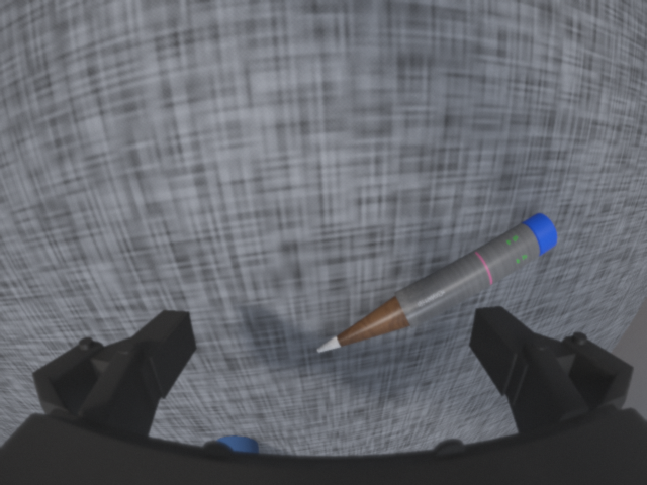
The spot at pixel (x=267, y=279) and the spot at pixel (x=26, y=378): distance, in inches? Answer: Approximately 7.8 inches.
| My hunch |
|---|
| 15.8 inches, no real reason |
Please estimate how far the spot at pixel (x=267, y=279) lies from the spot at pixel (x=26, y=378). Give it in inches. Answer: They're about 7.8 inches apart.
